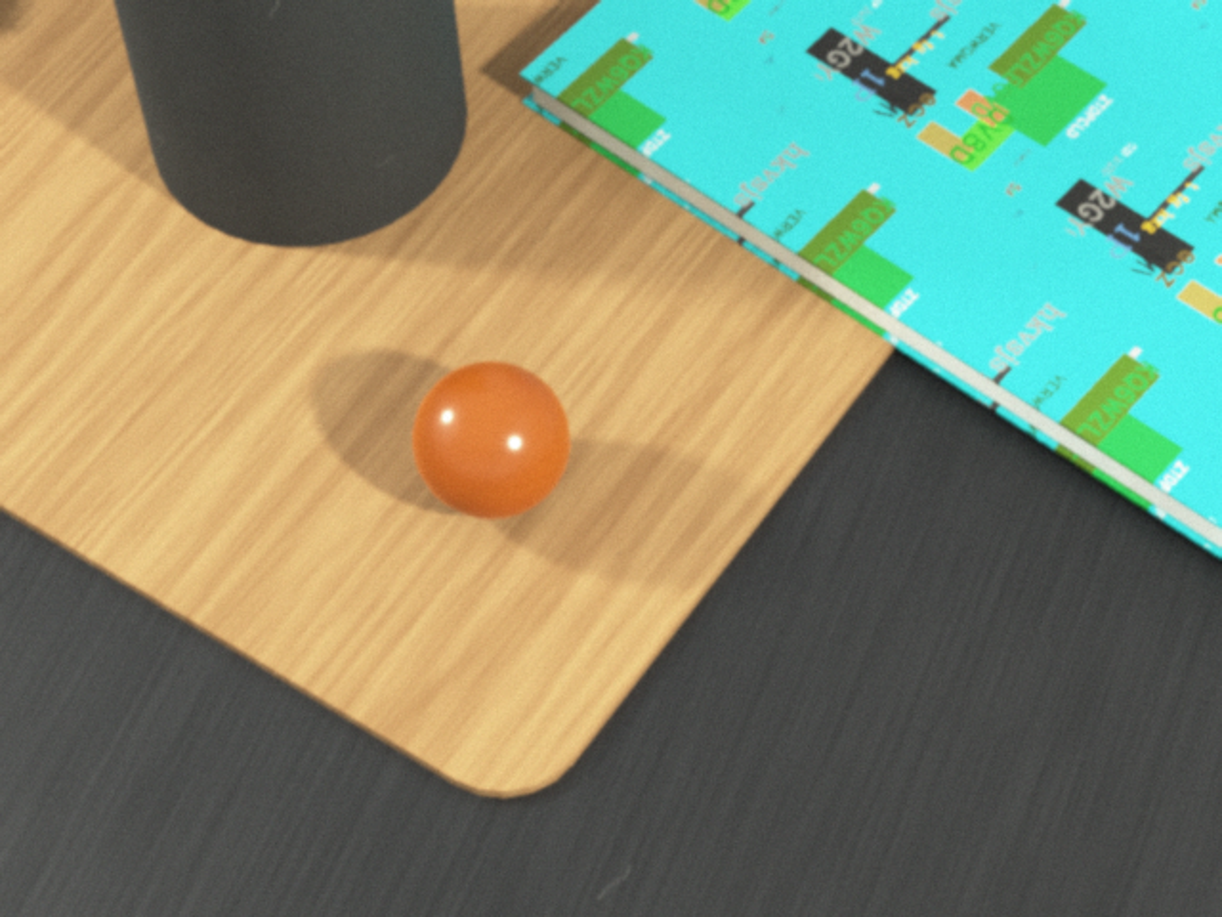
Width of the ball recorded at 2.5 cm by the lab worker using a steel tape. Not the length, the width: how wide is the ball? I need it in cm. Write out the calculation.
True size = 2.5 cm, as given
No estimate is needed, so the answer is 2.5 cm.
